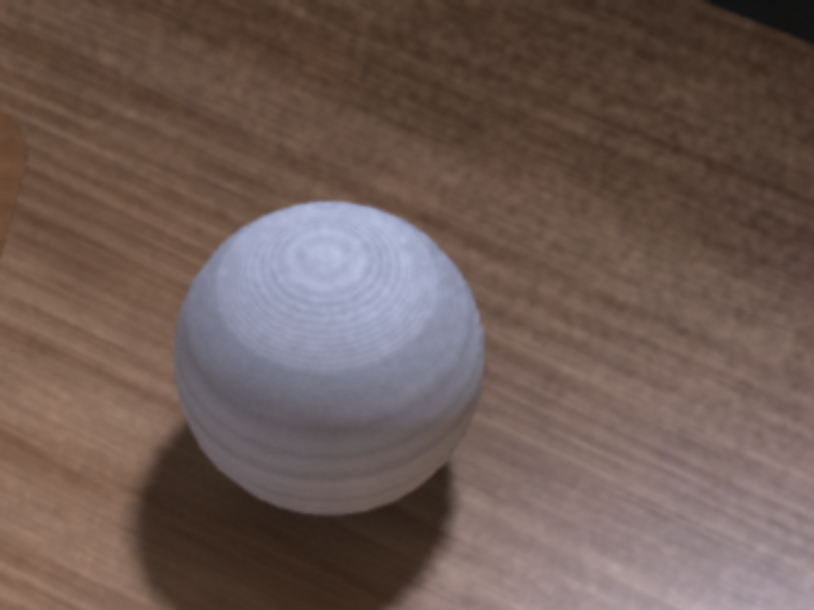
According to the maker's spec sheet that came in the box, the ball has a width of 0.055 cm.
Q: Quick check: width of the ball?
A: Roughly 0.055 m. The 0.055 cm figure must have the wrong number or unit.
